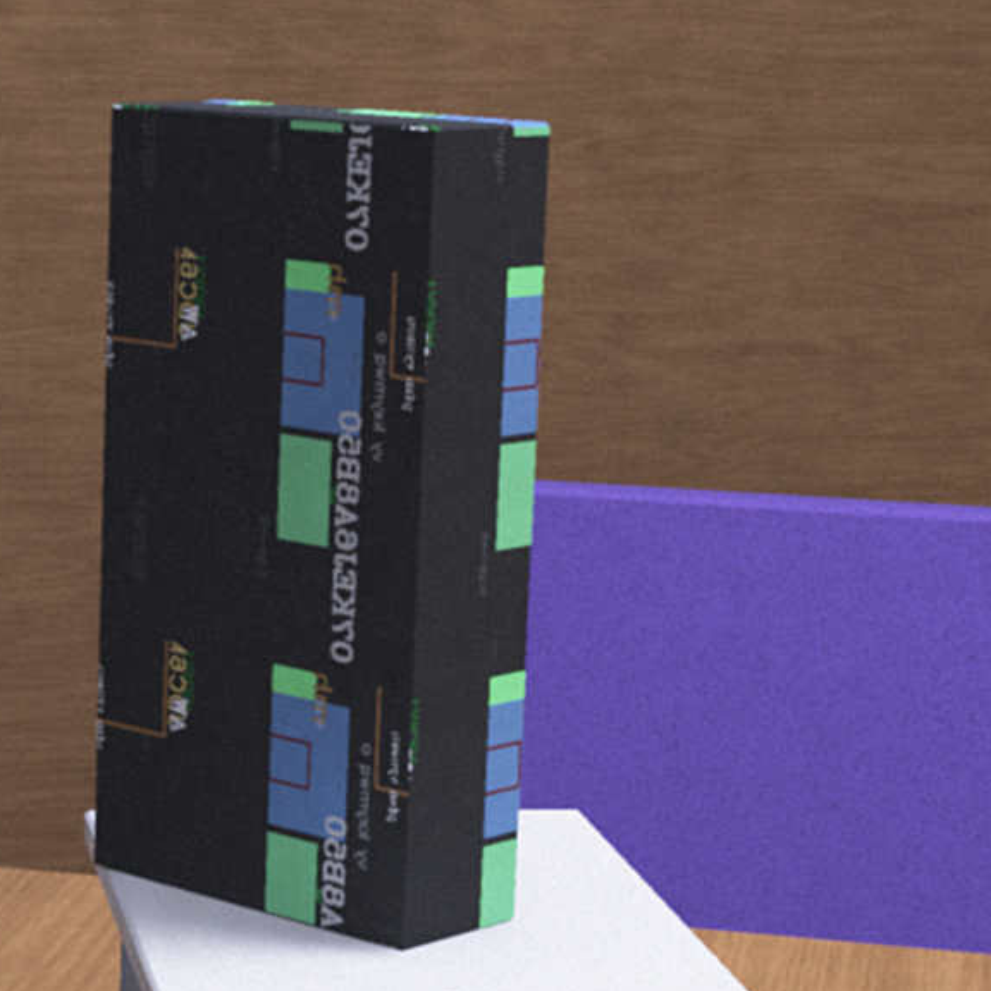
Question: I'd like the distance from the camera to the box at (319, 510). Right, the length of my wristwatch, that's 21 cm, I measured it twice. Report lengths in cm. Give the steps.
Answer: Real size ~ 17.3 cm
Endpoints: (295, 921), (331, 108)
Size in pixels = sqrt((331 - 295)**2 + (921 - 108)**2) = 814 px
Focal length ~ 3580 px
Distance = focal length * real size / size in pixels = 3580 * 17.3 / 814 = 76.1 cm
